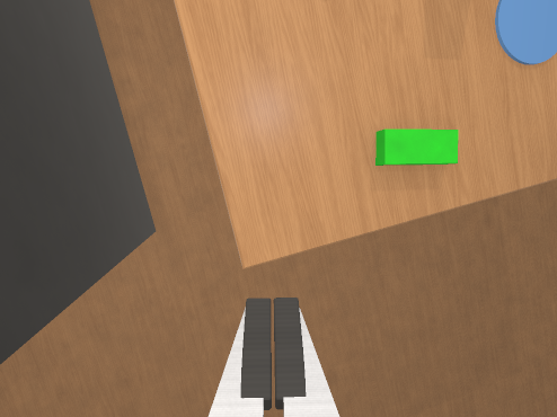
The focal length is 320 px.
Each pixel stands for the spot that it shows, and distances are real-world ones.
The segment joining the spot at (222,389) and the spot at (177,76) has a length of 99.4 cm.
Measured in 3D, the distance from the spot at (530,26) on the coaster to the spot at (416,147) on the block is 20.2 cm.
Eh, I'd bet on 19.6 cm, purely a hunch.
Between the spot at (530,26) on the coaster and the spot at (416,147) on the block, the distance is 20.2 cm.
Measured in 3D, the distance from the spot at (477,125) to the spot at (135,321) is 99.6 cm.
